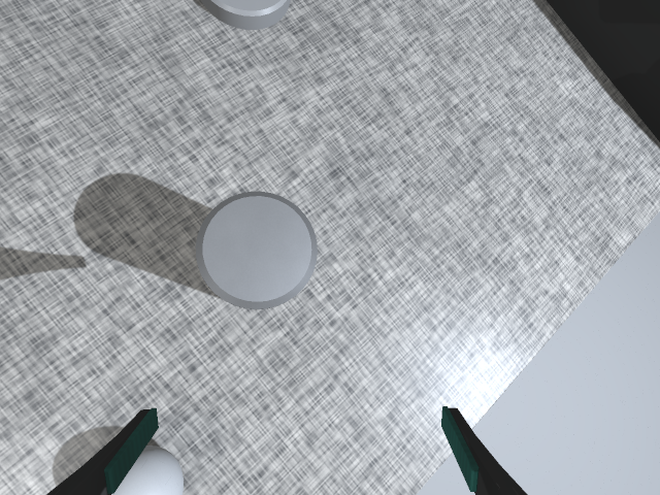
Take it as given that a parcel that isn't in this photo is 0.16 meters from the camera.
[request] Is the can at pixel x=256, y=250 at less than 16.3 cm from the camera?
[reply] no
